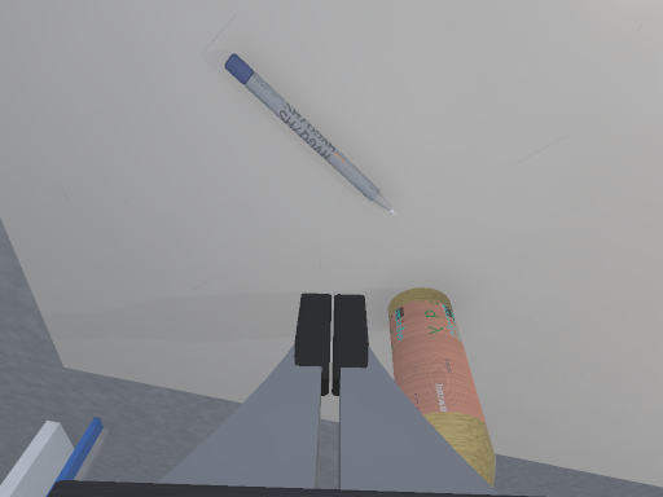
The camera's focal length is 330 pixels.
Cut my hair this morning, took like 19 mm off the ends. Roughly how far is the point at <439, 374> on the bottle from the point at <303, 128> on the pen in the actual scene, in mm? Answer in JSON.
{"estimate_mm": 182}
